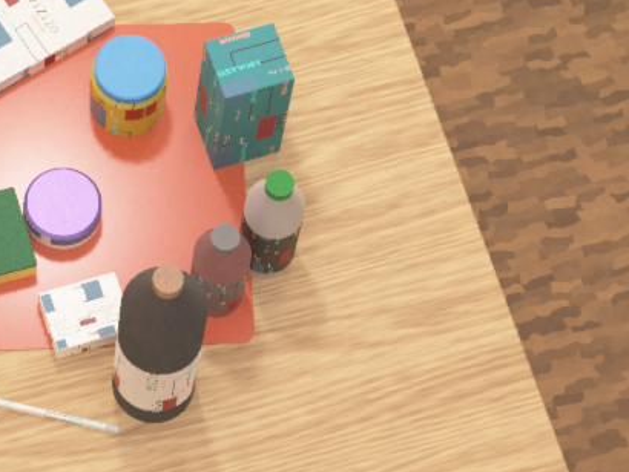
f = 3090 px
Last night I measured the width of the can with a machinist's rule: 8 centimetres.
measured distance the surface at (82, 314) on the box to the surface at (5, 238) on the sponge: 11 centimetres
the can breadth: 8 centimetres
